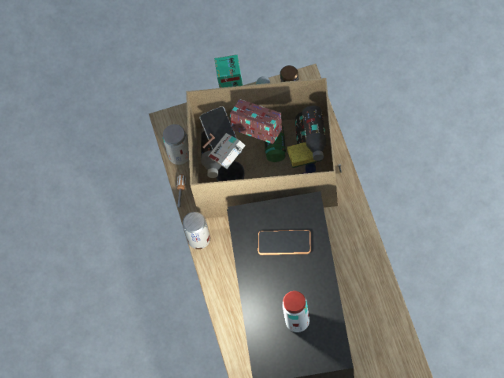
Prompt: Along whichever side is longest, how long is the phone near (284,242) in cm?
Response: 14 cm

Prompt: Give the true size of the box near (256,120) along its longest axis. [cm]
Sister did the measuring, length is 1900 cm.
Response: That 1900 cm doesn't fit this picture. I'd estimate 15 cm.

